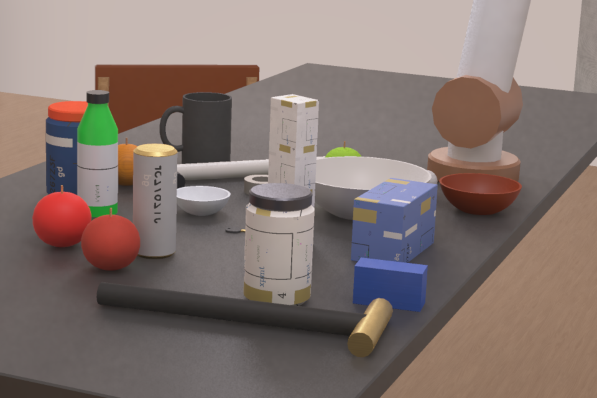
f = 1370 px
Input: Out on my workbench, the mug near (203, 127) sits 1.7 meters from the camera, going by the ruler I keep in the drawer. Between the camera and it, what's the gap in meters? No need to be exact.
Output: 1.7
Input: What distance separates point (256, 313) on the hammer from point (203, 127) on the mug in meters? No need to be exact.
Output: 0.6
